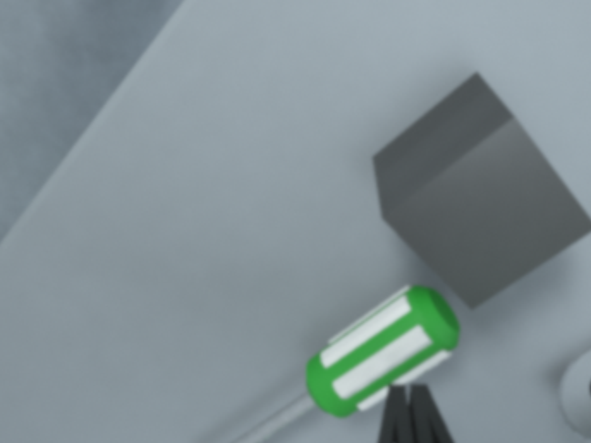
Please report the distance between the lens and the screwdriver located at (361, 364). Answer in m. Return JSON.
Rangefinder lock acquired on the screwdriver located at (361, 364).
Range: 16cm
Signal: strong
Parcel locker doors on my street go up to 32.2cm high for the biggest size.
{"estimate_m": 0.16}
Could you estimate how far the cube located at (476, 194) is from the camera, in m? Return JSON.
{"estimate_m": 0.116}
